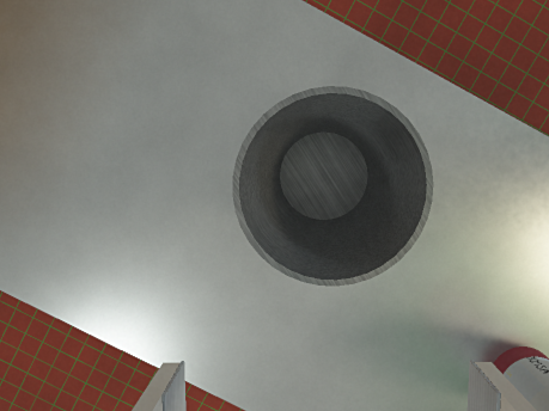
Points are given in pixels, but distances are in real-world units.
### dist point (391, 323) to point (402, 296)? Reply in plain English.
20 millimeters

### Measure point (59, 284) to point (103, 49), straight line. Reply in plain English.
Just about 159 millimeters.

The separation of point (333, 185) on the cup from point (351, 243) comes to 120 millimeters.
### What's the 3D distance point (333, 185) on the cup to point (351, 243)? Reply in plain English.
Straight line: 120 millimeters.

